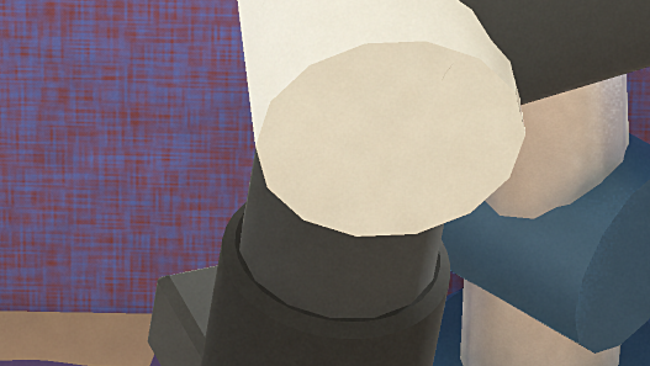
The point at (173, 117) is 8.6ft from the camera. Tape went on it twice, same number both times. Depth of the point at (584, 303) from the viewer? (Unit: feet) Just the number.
8.3
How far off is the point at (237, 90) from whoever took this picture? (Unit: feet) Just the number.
8.6
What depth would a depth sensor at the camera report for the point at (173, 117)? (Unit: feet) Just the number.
8.6
